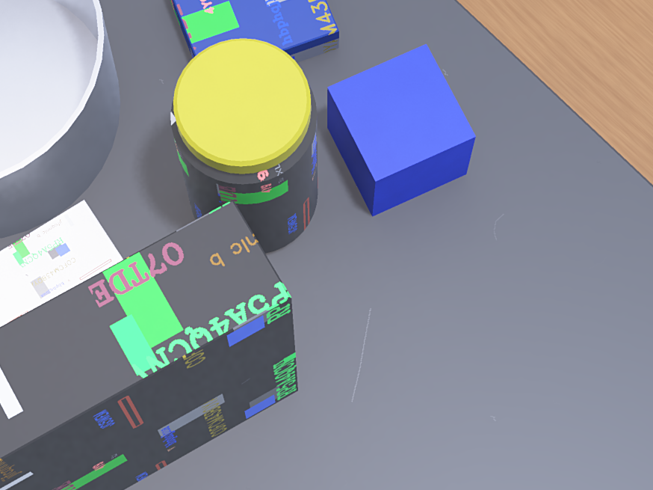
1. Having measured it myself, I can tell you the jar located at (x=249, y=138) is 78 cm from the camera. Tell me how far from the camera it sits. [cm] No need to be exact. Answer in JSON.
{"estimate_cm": 78}
